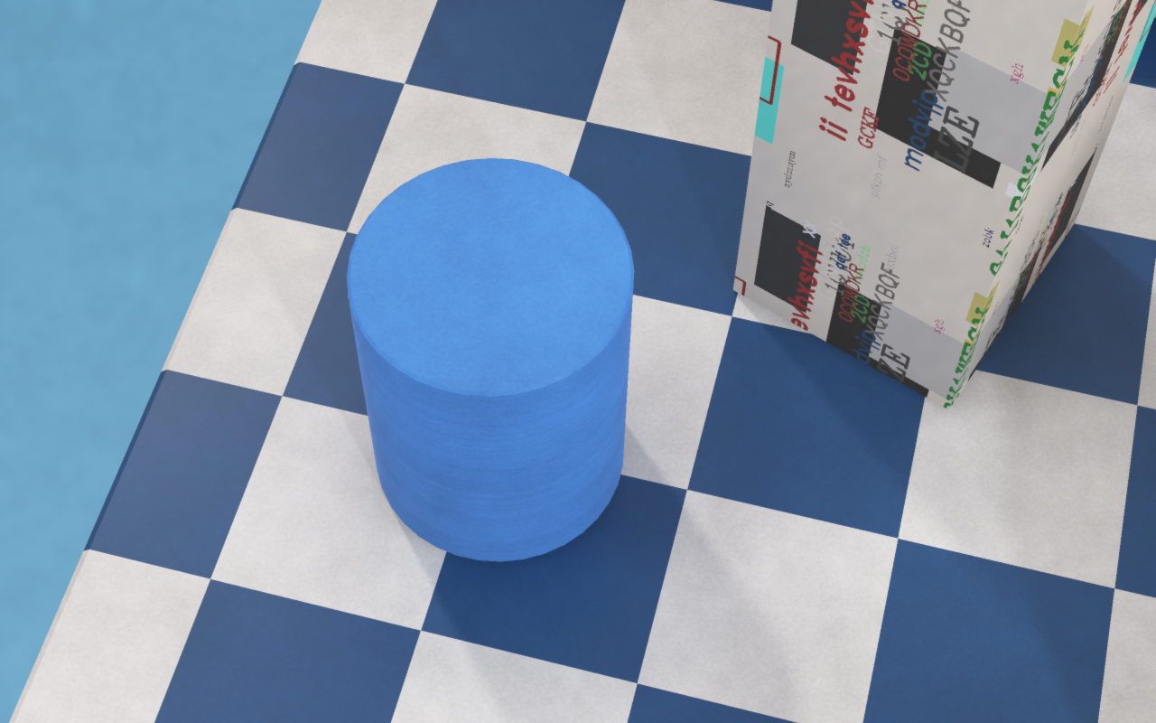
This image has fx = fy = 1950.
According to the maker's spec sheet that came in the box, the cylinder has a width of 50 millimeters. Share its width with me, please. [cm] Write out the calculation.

Physical size ≈ 5.0 cm (as stated)
No estimate is needed, so the answer is 5.0 cm.
